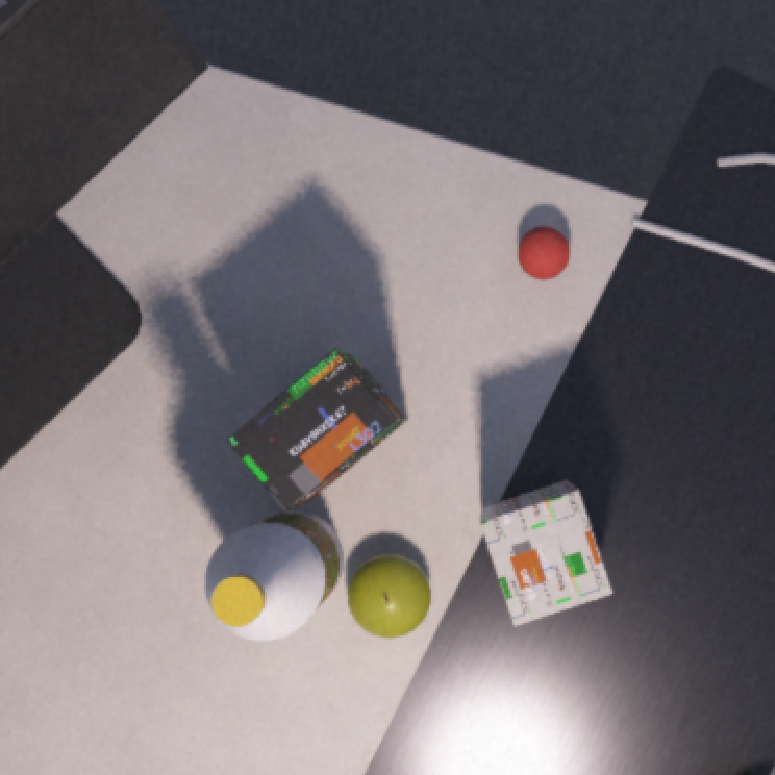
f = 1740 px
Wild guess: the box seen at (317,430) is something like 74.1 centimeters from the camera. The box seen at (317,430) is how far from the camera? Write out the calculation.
Physical size ≈ 9.9 cm
Edges: (258, 478), (373, 382)
Size in the image = √((373 - 258)² + (478 - 382)²) = 150 px
Depth = focal length × physical size / size in the image = 1740 × 9.9 / 150 = 114.8 cm
